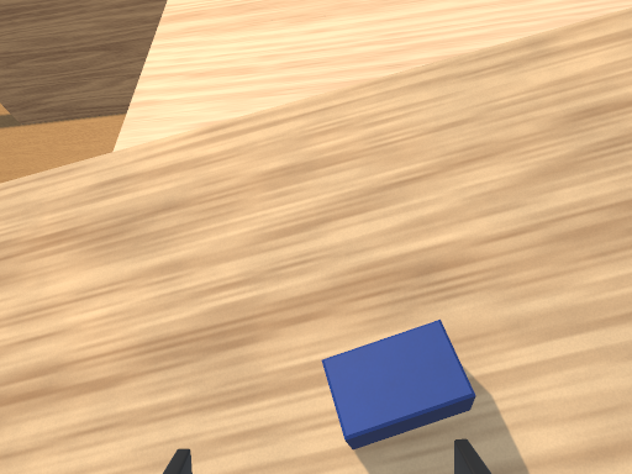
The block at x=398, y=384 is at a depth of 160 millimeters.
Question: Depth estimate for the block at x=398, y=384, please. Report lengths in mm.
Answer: 160 millimeters

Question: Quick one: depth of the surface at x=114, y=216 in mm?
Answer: About 257 millimeters

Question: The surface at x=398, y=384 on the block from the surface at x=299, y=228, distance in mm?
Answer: About 95 millimeters

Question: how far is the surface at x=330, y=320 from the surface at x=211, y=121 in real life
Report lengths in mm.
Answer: About 149 millimeters

